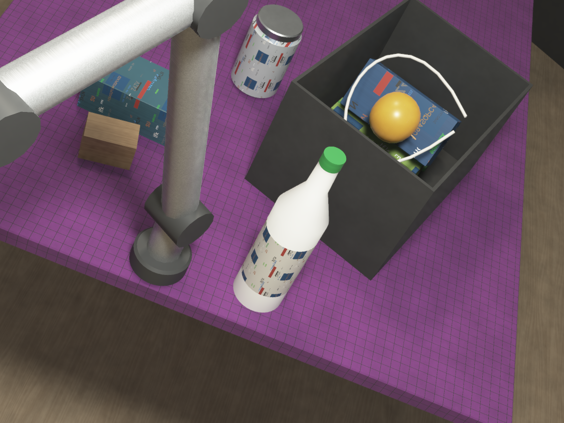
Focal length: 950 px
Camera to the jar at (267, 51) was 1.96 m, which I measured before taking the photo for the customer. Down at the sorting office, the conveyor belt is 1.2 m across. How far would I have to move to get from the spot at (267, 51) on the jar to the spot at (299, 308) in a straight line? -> Approx. 0.56 m
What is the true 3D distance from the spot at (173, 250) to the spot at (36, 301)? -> Approx. 1.3 m
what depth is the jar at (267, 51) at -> 1.96 m
